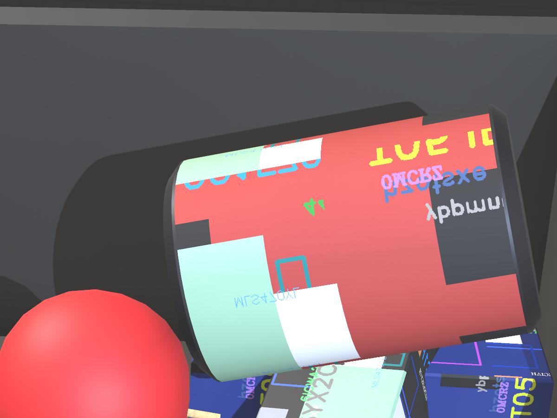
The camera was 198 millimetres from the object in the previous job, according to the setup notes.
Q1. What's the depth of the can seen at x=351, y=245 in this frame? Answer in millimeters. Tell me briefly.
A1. Somewhere near 465 millimetres.

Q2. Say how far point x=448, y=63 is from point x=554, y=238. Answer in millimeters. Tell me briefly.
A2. I'd say 87 millimetres.

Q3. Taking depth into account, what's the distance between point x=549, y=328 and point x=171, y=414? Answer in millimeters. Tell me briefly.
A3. About 220 millimetres apart.

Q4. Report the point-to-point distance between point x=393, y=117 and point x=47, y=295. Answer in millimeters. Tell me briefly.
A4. It comes to 177 millimetres.

